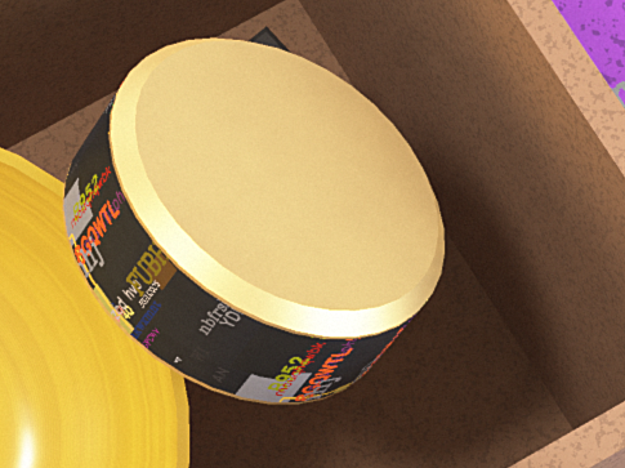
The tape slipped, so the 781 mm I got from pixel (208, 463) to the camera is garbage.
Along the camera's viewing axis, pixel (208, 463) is 758 mm out.
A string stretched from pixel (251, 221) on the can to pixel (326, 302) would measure 25 mm.
